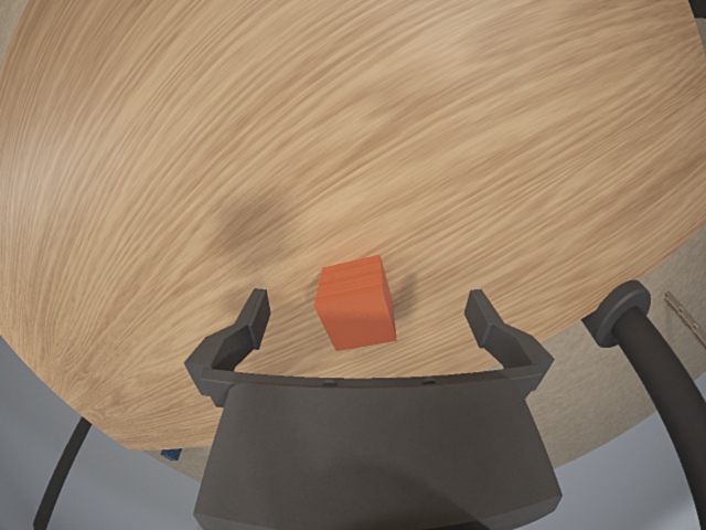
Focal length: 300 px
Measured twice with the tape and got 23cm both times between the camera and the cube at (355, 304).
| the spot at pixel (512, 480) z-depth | 6.9cm. |
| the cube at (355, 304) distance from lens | 23cm. |
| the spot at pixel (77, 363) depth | 45.3cm. |
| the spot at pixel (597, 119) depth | 18.3cm. |
